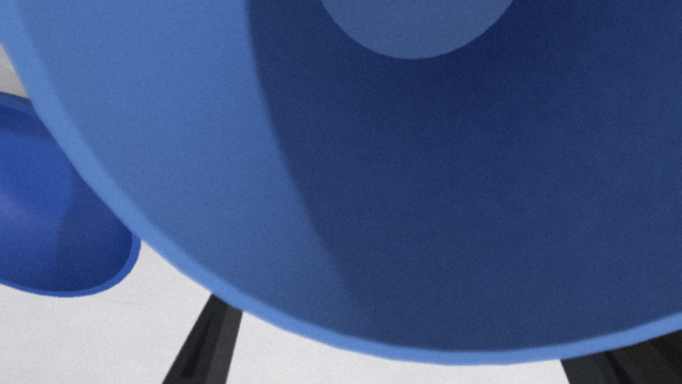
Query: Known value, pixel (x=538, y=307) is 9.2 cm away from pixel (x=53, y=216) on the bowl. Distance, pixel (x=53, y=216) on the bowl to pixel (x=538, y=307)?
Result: 9.2 cm.
